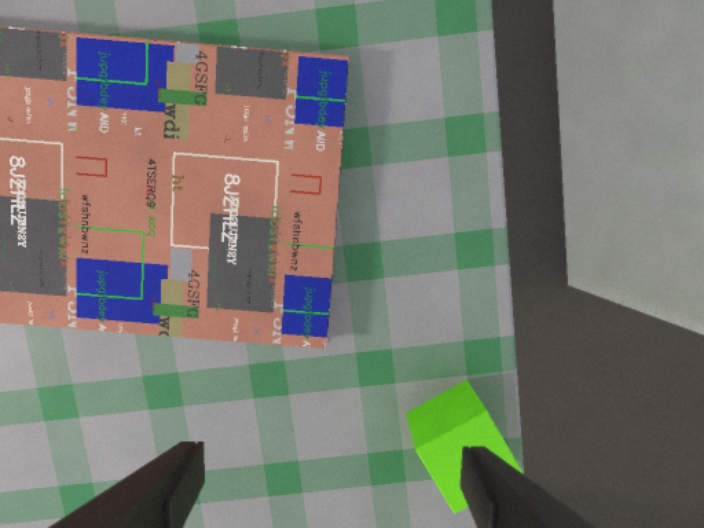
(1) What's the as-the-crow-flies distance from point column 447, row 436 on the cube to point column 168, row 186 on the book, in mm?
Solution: ~171 mm.
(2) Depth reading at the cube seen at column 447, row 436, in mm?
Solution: ~195 mm.
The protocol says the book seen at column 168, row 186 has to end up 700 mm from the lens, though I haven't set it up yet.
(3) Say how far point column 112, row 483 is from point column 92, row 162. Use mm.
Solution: ~168 mm.
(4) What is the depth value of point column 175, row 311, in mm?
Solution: ~214 mm.
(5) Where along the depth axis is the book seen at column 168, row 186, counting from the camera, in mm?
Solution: ~206 mm.
